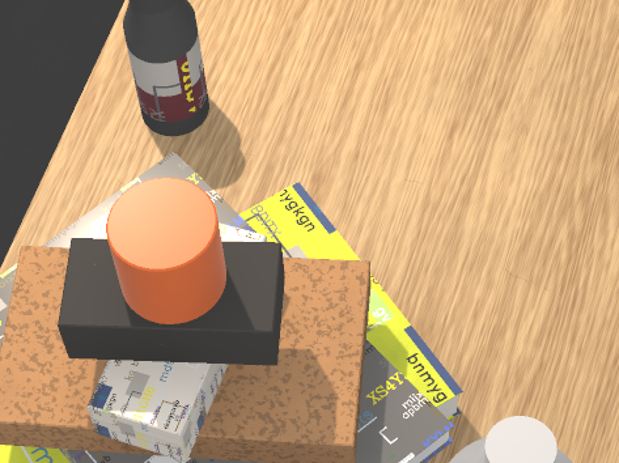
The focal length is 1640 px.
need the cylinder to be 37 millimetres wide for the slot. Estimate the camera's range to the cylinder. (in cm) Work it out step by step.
True size ≈ 5.0 cm
Edges: (115, 263), (220, 237)
Size in pixels = √((220 - 115)² + (263 - 237)²) = 108 px
Depth = focal length · true size / size in pixels = 1640 · 5.0 / 108 = 75.9 cm
